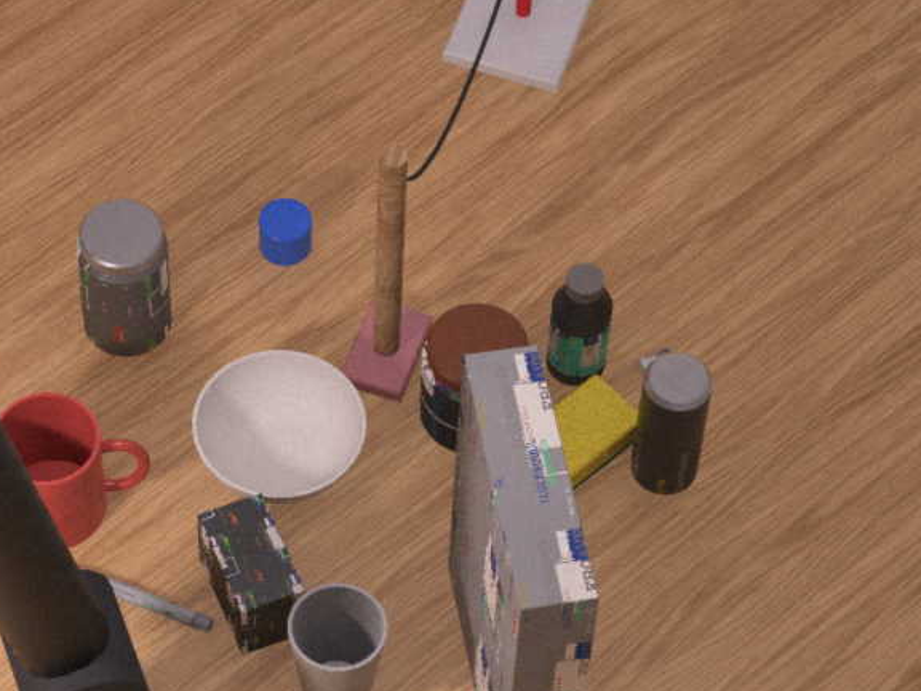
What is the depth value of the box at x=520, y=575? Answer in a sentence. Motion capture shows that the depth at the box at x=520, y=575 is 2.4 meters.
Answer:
I'll go with the given 2.4 meters.
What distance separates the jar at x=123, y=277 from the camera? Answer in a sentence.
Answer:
The camera is 2.77 meters from the jar at x=123, y=277.
